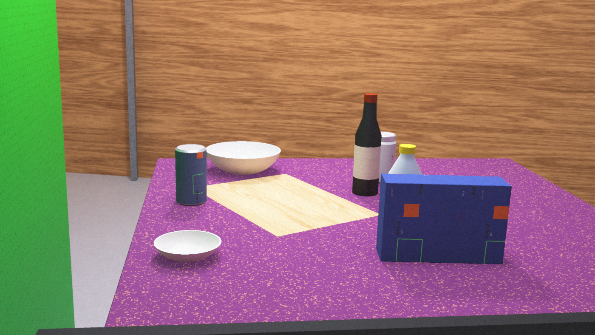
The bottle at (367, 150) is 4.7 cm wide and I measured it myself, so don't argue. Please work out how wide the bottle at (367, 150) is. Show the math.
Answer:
Real span: about 4.7 cm (from the question)
So the width is 4.7 cm.
